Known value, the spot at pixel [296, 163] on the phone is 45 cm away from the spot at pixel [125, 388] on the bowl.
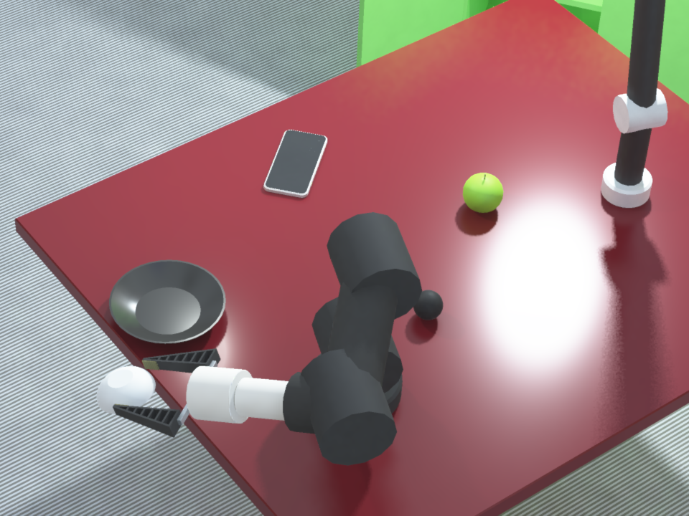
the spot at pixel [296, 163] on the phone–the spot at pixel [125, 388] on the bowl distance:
45 cm
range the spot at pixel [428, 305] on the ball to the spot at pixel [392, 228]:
20 cm
